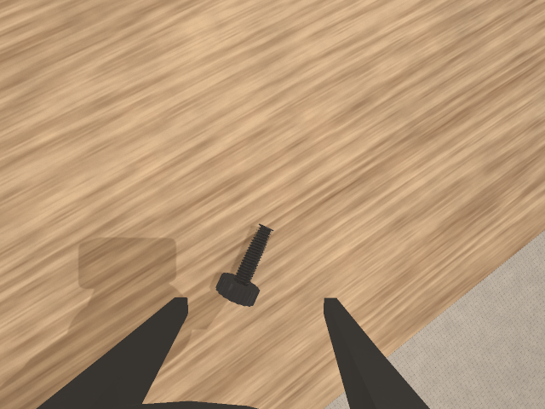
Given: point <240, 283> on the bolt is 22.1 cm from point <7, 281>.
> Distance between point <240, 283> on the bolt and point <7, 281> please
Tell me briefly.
As the crow flies, point <240, 283> on the bolt to point <7, 281> is 22.1 cm.
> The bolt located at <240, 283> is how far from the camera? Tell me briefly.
Measured from the camera, the bolt located at <240, 283> is 23.5 cm away.
